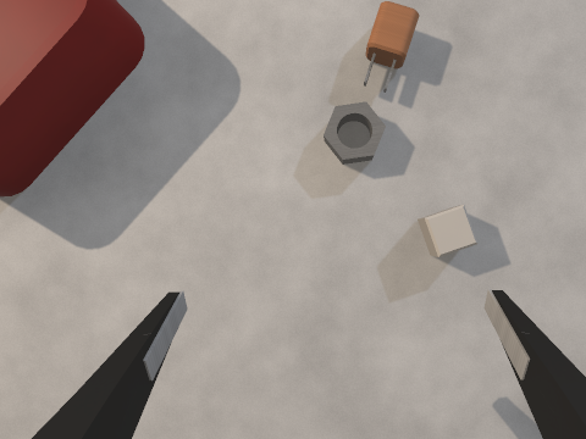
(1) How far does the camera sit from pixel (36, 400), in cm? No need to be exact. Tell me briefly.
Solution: About 27 centimeters from the camera.
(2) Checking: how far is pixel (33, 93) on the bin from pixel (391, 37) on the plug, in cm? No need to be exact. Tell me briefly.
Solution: Roughly 20 centimeters.
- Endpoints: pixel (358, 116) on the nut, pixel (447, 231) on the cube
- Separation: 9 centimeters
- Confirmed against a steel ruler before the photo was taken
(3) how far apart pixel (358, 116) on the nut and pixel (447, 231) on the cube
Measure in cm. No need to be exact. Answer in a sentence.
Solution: I'll go with the given 9 centimeters.
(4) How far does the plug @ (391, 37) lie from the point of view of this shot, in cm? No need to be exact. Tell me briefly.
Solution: Depth: 24 centimeters.
